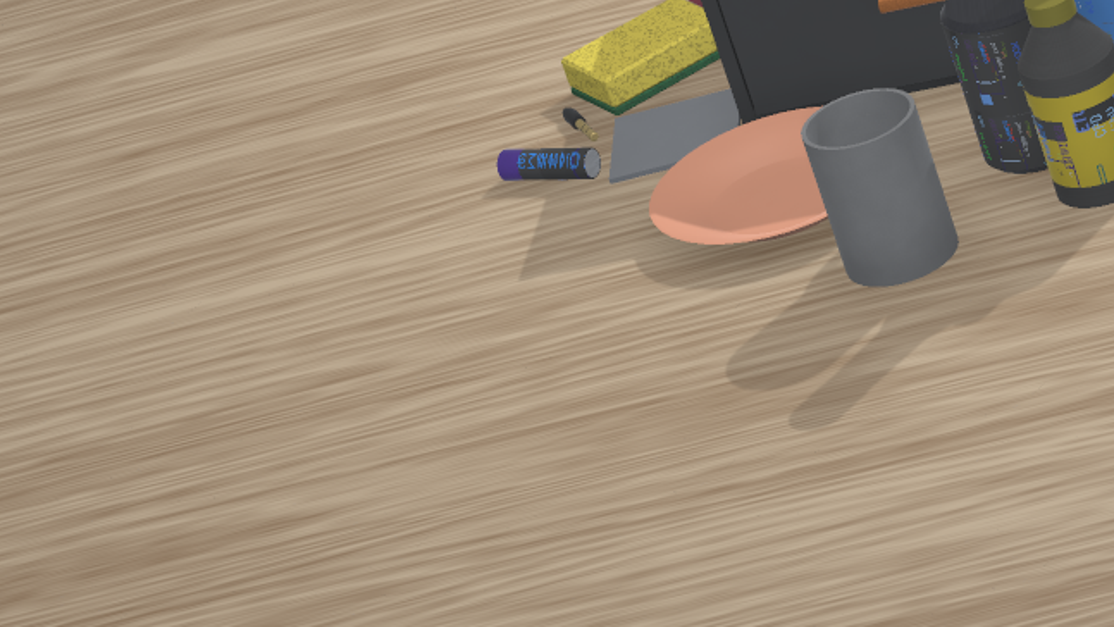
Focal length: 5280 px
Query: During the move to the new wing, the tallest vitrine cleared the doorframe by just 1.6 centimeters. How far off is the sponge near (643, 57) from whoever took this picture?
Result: 357 centimeters.
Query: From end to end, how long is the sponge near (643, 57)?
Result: 10 centimeters.
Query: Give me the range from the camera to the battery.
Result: 350 centimeters.
